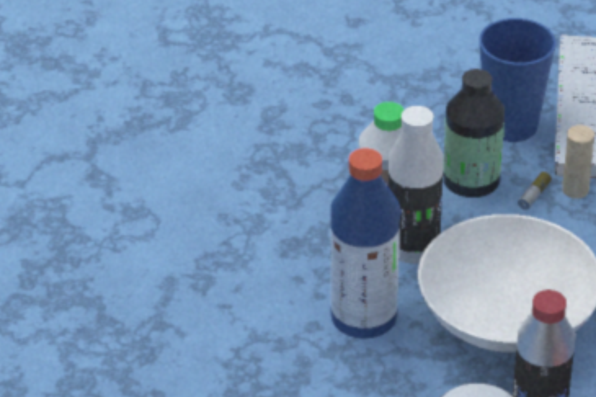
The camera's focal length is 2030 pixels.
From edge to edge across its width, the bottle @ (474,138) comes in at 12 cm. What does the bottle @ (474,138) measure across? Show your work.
Real size = 12.0 cm (as stated)
So the width is 12.0 cm.
